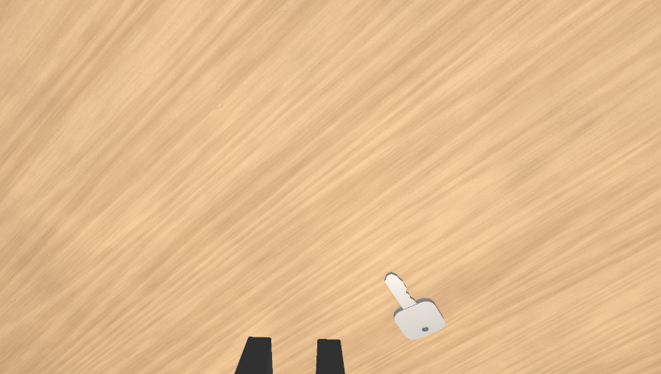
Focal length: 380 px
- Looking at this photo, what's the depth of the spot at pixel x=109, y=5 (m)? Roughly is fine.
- approx. 0.15 m
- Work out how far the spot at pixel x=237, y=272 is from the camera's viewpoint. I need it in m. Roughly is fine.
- approx. 0.21 m
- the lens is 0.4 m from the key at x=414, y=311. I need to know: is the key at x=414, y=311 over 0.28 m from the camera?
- yep
